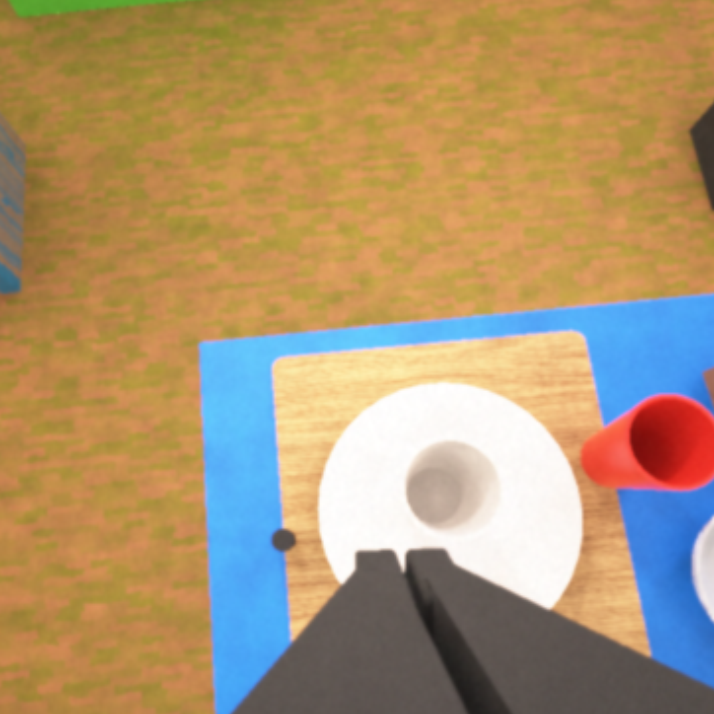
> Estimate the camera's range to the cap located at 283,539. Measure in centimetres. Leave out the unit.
46.4
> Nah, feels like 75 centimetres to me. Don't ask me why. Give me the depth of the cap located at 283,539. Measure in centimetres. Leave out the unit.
46.4
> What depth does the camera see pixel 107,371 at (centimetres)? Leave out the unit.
139.3
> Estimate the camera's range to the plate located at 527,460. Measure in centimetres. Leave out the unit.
51.1
